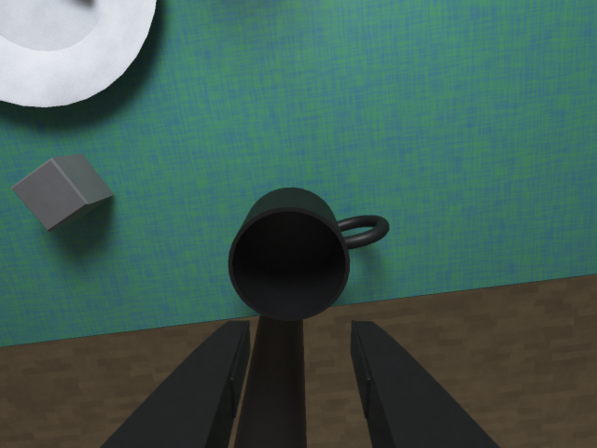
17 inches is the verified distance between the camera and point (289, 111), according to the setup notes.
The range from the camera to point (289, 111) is 17 inches.
